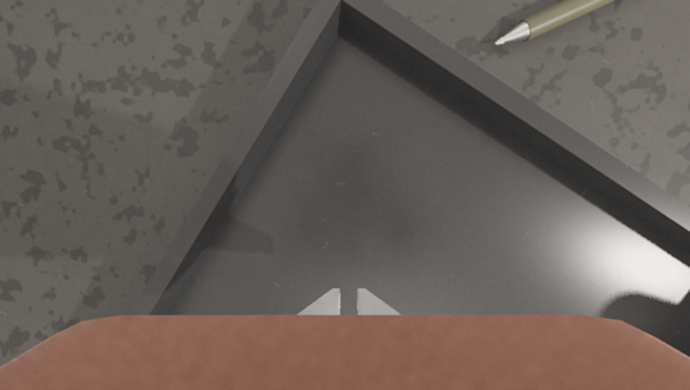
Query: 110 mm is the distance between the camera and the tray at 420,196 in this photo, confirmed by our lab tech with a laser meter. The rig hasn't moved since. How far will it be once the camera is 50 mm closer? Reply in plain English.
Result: That comes to 60 mm.
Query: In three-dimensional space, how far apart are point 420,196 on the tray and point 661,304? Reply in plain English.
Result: 94 mm
